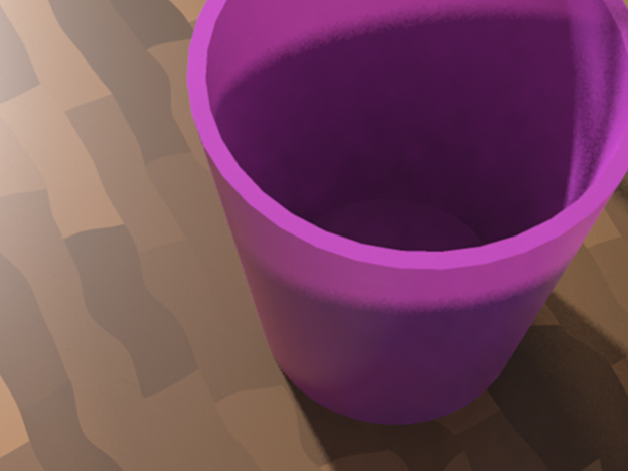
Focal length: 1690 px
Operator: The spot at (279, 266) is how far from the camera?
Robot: 27 cm.
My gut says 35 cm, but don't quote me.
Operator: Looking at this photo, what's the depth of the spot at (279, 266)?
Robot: 27 cm.
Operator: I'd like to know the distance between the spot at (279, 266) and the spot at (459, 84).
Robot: 6.5 cm.
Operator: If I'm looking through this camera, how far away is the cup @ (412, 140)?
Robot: 33.1 cm.
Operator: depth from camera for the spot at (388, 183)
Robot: 34.1 cm.
